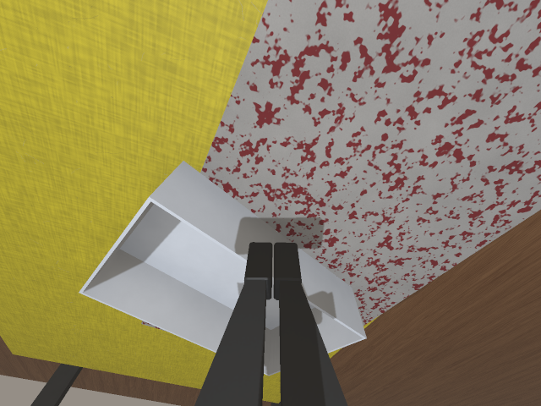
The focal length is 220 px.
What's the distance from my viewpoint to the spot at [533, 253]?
It's roughly 1411 mm from the lens.
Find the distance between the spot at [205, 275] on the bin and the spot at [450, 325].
Roughly 2471 mm.
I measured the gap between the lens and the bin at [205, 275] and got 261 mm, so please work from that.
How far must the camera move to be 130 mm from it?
That would be 131 mm.
